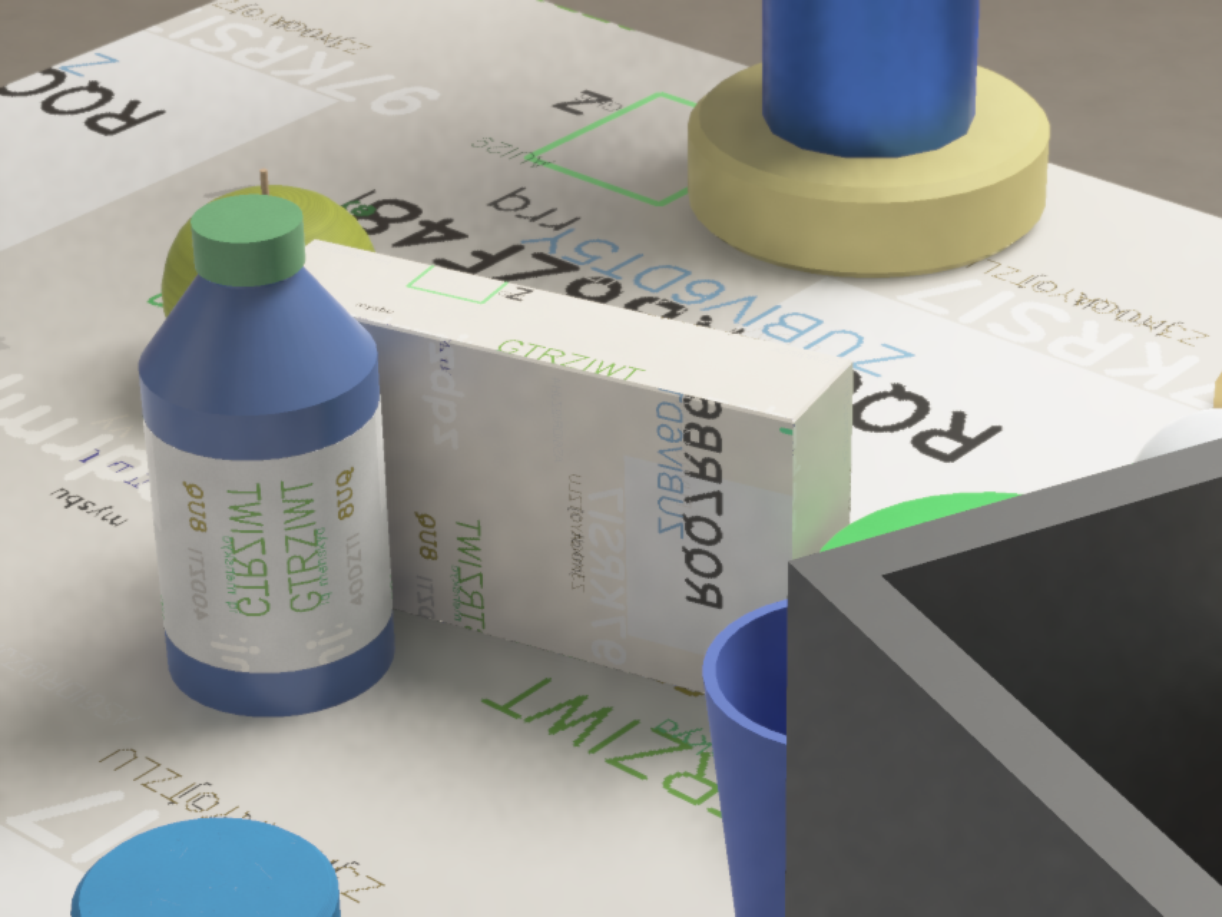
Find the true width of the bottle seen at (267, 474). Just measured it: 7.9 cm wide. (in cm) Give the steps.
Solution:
True span ≈ 7.9 cm (your figure)
No estimate is needed, so the answer is 7.9 cm.
